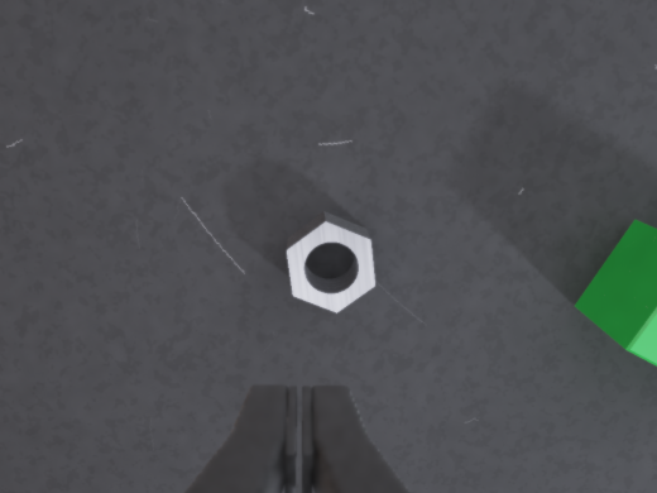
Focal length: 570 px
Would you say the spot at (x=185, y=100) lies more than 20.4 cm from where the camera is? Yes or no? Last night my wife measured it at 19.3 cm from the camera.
No
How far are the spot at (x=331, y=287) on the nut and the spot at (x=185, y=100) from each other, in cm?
8.2 cm
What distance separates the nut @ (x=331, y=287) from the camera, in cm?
20.5 cm
